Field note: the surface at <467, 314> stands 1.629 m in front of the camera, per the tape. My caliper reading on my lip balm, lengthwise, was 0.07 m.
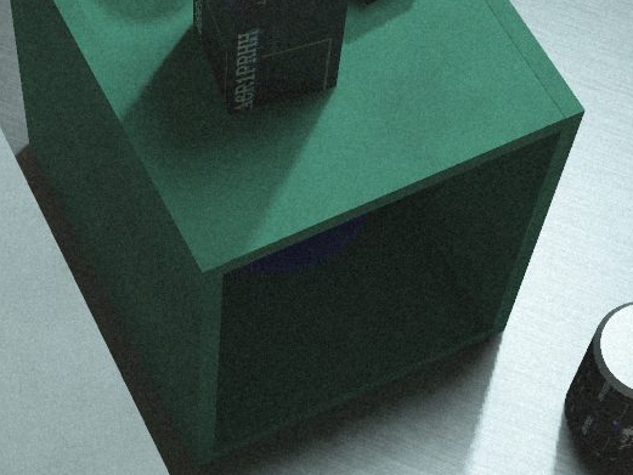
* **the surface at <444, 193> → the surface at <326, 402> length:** 0.207 m
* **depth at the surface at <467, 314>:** 1.629 m
